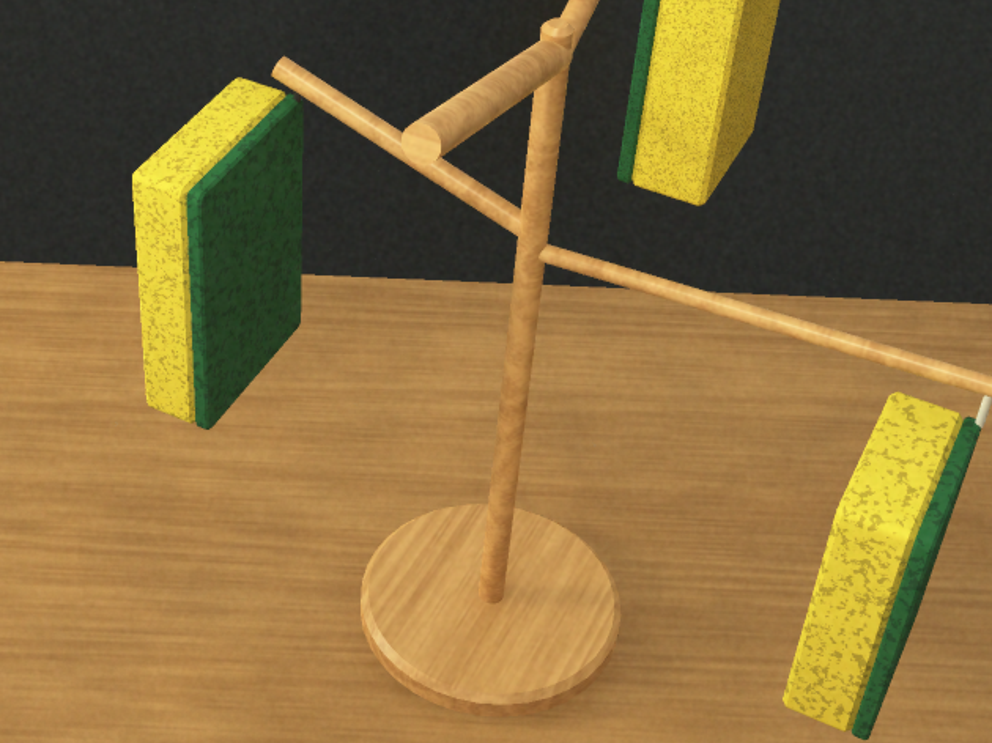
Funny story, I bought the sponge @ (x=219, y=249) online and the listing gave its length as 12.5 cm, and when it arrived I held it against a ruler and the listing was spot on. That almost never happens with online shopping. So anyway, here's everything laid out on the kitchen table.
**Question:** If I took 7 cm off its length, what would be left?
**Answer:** 5.5 cm

